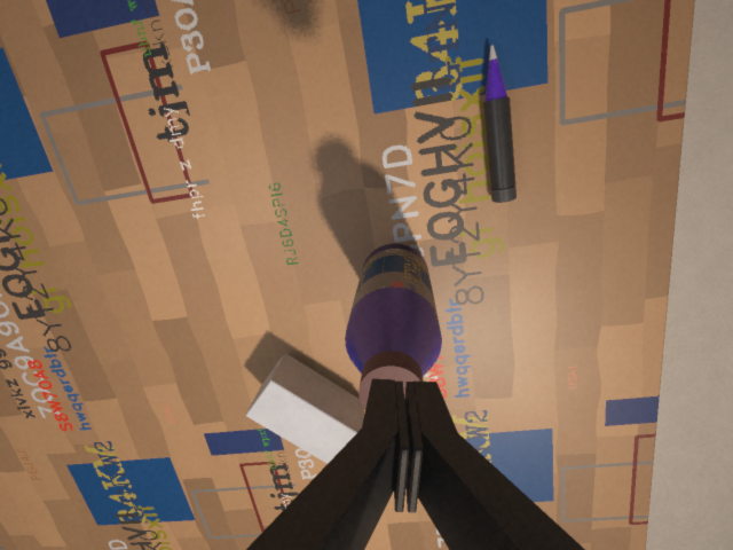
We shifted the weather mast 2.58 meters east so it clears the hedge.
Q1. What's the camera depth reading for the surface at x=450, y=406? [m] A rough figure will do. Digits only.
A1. 0.37

